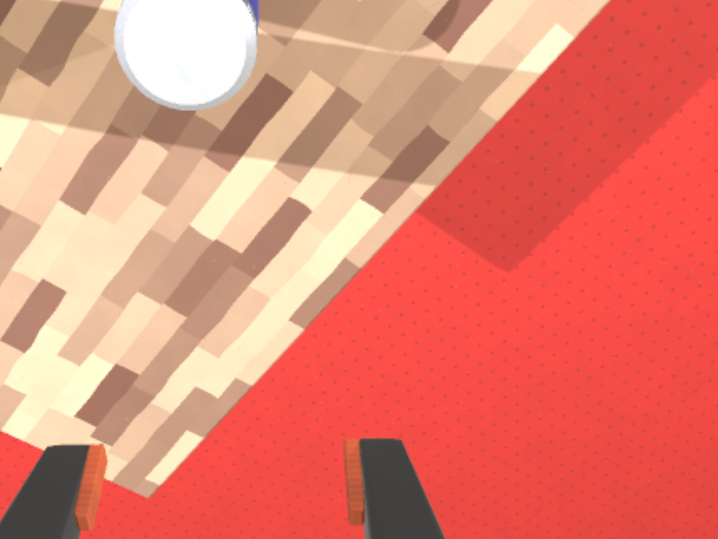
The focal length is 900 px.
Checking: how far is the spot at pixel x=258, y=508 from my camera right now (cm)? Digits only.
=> 161.7
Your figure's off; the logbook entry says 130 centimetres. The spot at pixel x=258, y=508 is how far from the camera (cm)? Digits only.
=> 130
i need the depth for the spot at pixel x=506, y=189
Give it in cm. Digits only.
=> 104.1
